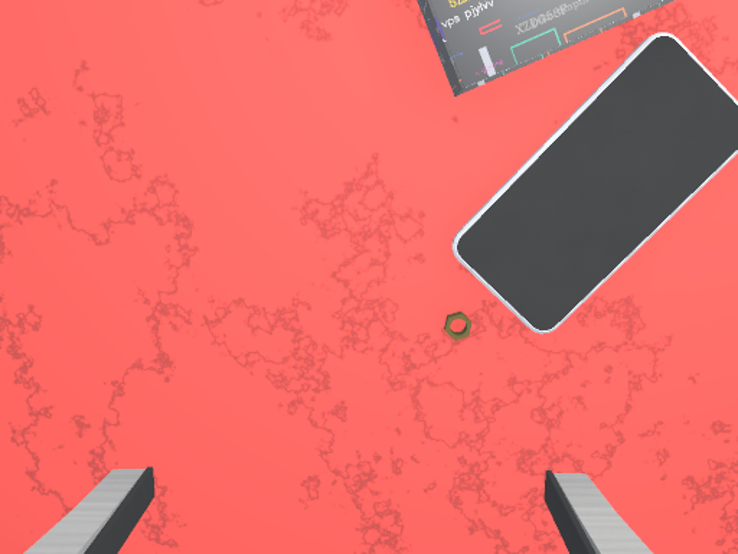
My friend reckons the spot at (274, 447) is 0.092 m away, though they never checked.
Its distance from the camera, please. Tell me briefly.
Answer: Roughly 0.347 m from the viewpoint.
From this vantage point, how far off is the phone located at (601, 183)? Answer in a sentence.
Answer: That's 0.31 m.
